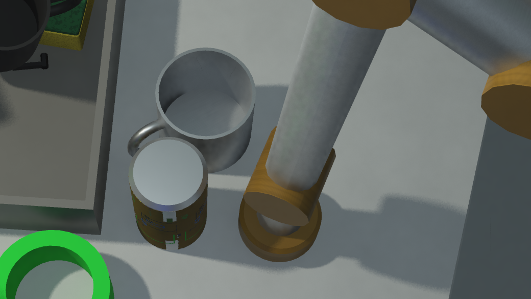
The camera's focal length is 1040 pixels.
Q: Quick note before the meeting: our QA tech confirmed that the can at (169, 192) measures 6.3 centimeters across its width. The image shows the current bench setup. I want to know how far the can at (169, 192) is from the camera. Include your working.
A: True size ≈ 6.3 cm (your figure)
Endpoints: (132, 198), (207, 188)
Apparent size = √((207 - 132)² + (198 - 188)²) = 76 px
Distance from the camera = focal length × true size / apparent size = 1040 × 6.3 / 76 = 86.2 cm
